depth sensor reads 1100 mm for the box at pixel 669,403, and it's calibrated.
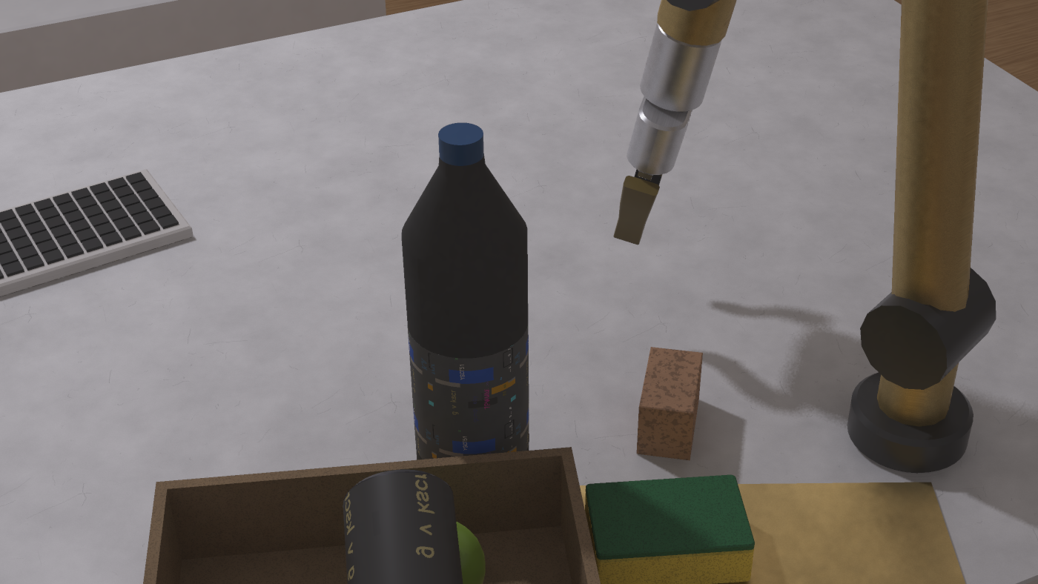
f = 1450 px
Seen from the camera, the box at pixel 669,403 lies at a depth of 1100 mm.
